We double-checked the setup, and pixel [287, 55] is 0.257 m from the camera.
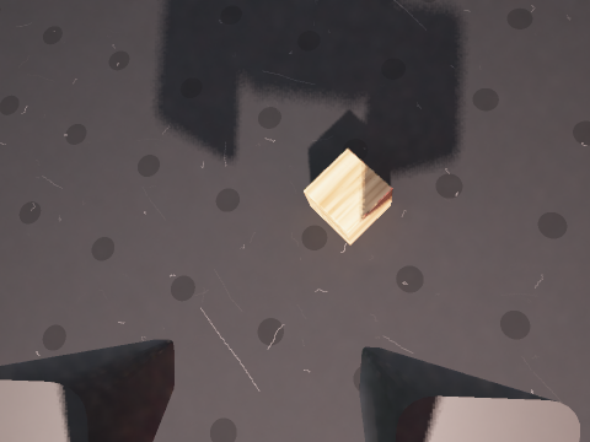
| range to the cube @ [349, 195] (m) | 0.203 |
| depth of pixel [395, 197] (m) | 0.228 |
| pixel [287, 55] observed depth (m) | 0.257 |
